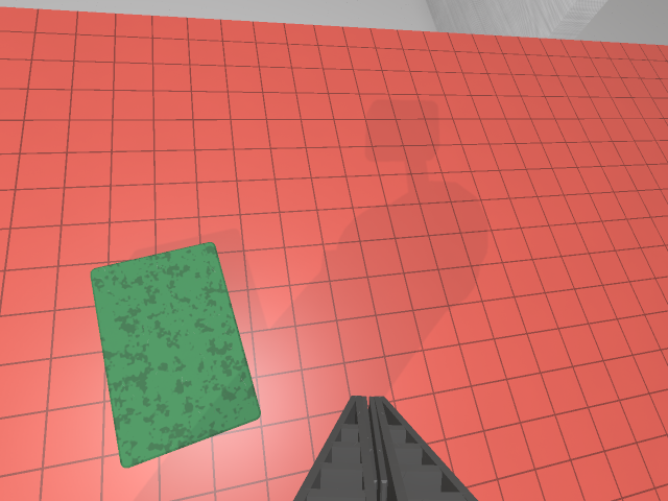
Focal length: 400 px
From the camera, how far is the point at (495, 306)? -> roughly 27.7 cm
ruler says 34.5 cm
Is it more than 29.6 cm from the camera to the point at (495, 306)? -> yep
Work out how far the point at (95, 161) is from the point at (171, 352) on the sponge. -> roughly 18.1 cm
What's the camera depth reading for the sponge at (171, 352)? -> roughly 24.5 cm
